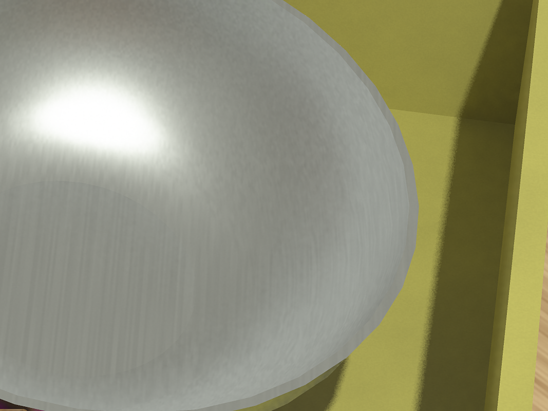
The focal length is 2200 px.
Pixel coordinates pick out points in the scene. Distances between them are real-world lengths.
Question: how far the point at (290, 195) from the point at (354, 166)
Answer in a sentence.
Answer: The distance from the point at (290, 195) to the point at (354, 166) is 0.025 m.

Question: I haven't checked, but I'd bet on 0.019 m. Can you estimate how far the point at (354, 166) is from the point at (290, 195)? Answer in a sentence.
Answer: Between the point at (290, 195) and the point at (354, 166), the distance is 0.025 m.

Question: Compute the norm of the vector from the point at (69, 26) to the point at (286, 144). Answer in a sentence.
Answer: A straight line from the point at (69, 26) to the point at (286, 144) would be 0.081 m long.

